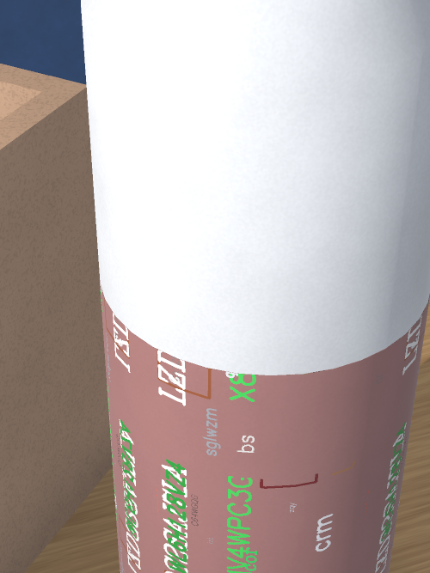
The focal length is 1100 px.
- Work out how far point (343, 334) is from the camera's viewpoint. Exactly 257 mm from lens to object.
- 257 mm
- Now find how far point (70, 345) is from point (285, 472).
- 131 mm
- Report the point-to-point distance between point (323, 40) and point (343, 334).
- 74 mm
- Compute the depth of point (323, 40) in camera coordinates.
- 213 mm
